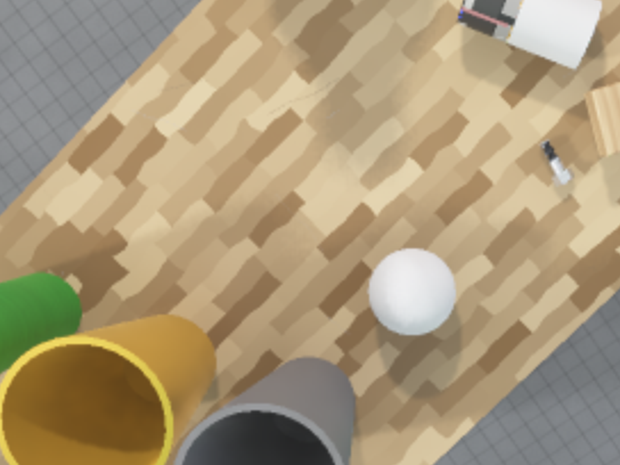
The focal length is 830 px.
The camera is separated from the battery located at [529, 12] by 372 millimetres.
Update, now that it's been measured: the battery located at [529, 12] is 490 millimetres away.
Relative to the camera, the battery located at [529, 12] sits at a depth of 490 millimetres.
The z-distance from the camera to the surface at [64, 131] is 594 millimetres.
